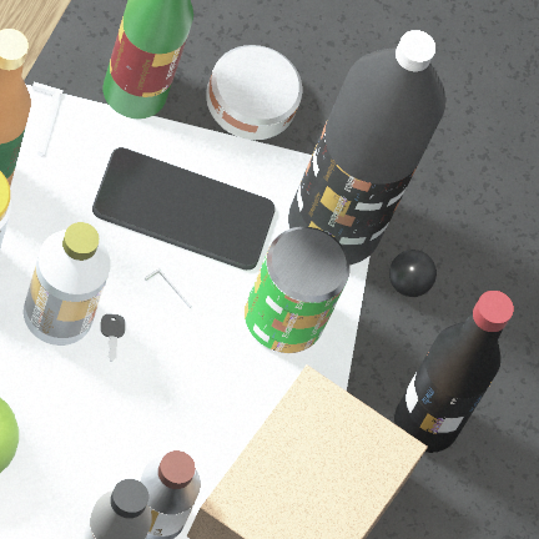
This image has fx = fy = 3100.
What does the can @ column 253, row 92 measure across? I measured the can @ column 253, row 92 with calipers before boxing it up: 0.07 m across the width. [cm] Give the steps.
True size: about 7.0 cm, as given
There's nothing to calculate: the width is 7.0 cm.
